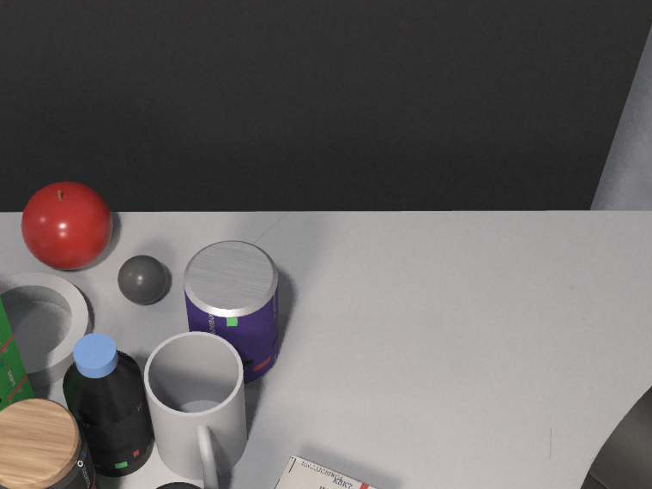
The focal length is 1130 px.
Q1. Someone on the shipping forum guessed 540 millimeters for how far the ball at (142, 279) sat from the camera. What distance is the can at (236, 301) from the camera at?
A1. 868 millimeters

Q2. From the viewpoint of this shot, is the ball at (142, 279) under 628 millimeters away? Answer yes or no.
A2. No

